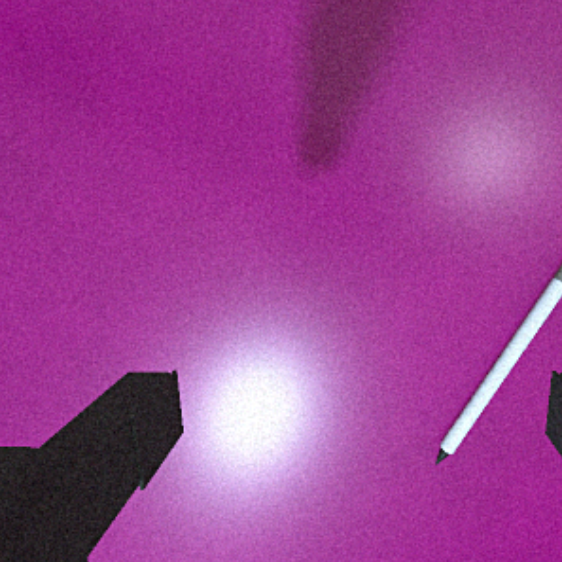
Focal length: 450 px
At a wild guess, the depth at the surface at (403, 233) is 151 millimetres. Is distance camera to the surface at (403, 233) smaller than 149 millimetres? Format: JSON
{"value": false}

